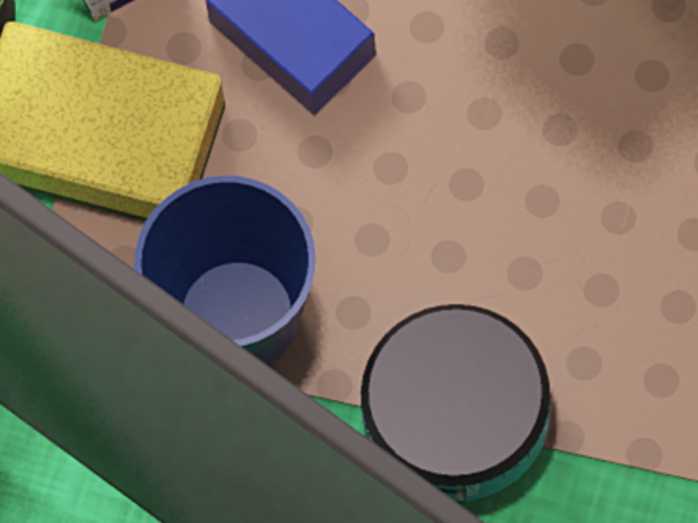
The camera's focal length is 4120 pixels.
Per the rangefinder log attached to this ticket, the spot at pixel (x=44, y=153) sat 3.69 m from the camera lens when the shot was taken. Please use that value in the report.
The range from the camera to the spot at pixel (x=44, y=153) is 3.69 m.
